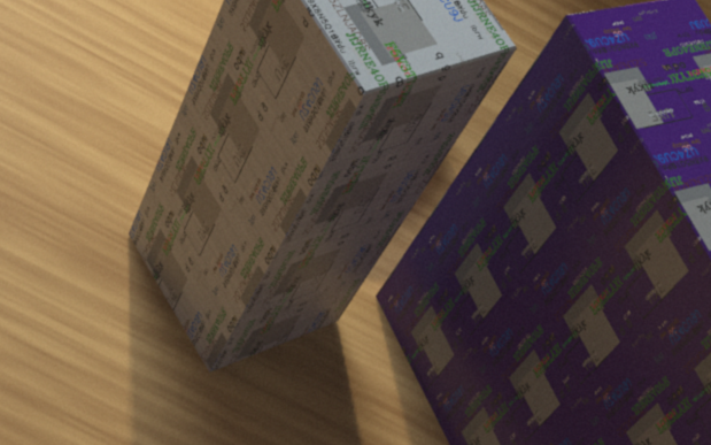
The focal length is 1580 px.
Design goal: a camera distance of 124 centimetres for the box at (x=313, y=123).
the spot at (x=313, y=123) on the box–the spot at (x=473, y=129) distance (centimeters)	27
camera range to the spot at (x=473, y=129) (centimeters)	83
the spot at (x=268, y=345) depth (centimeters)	71
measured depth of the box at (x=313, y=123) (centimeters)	57
